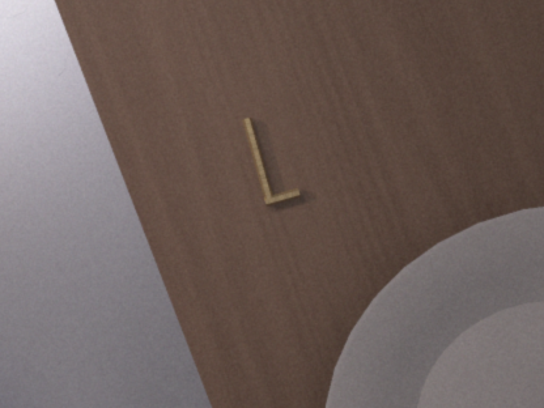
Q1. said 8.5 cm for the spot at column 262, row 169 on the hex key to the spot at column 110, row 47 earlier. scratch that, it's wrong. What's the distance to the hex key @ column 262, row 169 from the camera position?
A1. It's roughly 34.5 cm from the lens.

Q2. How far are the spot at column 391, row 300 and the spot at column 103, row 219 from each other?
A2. 17.7 cm

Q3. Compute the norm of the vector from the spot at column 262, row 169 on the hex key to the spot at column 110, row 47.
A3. Estimated: 11.8 cm.

